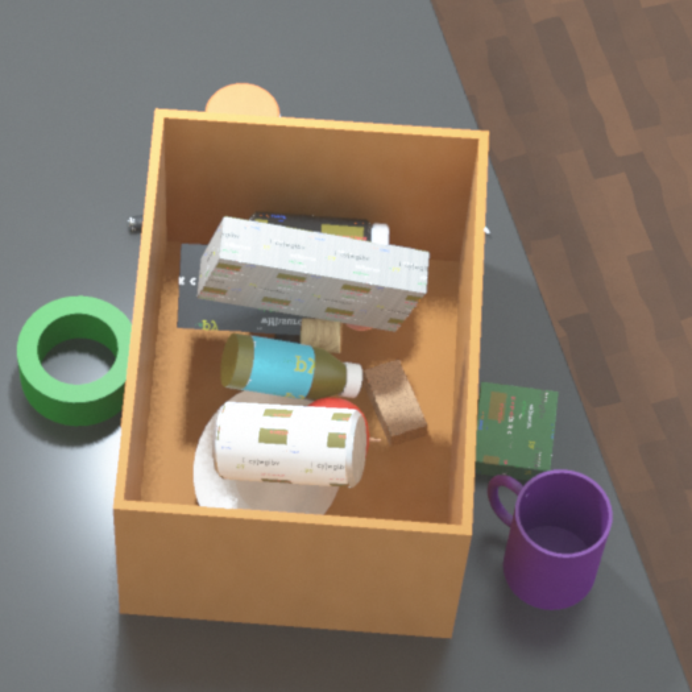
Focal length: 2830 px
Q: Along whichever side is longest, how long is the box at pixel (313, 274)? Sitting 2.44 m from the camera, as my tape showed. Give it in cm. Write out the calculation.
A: Depth: about 244.0 cm (as stated)
Endpoints: (203, 256), (425, 293)
Apparent size = sqrt((425 - 203)^2 + (293 - 256)^2) = 225 px
Physical size = depth * apparent size / focal length = 244.0 * 225 / 2830 = 19.4 cm
